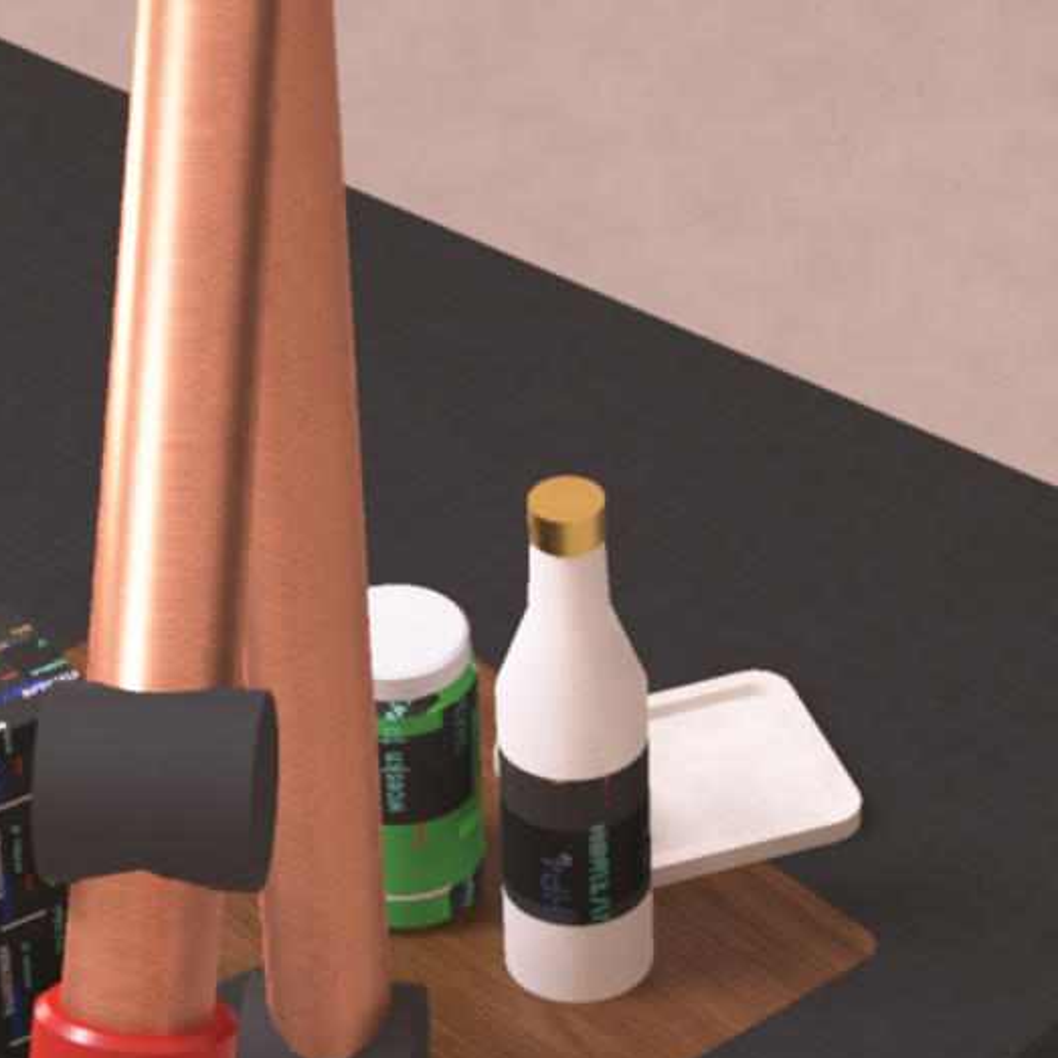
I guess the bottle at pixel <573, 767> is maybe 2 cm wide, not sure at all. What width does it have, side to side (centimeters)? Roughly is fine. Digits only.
6
